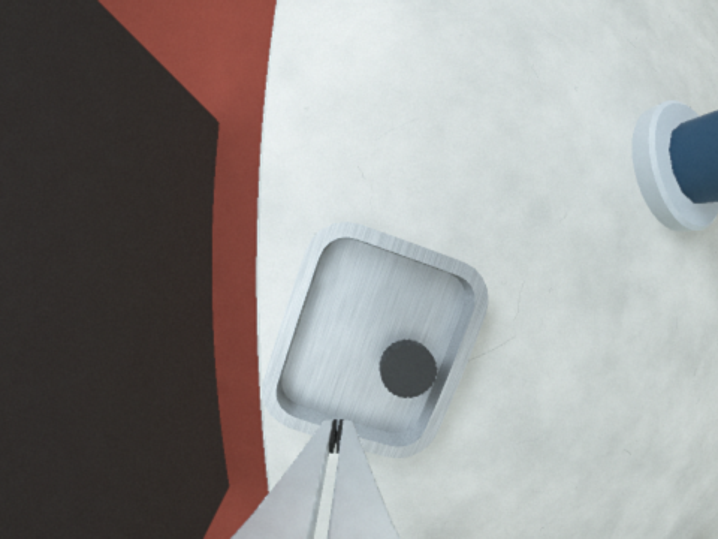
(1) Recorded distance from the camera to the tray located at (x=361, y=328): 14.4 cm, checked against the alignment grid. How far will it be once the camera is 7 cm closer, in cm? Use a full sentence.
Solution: That comes to 7.4 cm.
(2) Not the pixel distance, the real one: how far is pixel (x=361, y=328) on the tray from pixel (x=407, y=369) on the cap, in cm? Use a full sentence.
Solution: The segment joining pixel (x=361, y=328) on the tray and pixel (x=407, y=369) on the cap has a length of 2.4 cm.
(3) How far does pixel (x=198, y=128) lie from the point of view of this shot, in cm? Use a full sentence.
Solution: Seen from the camera, pixel (x=198, y=128) lies at a depth of 57.7 cm.
